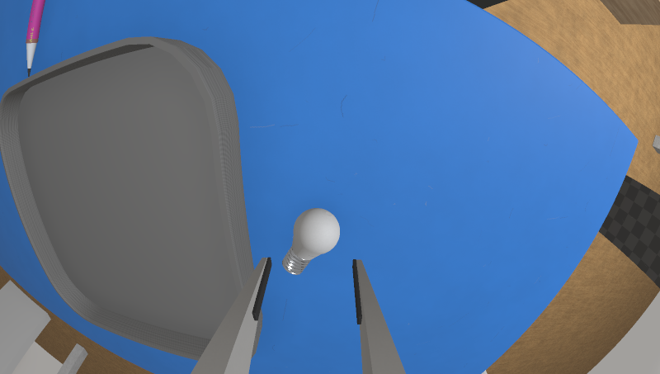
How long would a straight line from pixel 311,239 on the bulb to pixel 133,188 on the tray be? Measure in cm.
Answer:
about 15.4 cm
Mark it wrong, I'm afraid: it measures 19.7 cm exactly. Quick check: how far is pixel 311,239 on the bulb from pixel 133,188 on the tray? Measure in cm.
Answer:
19.7 cm
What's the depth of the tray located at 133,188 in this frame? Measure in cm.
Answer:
about 23.3 cm
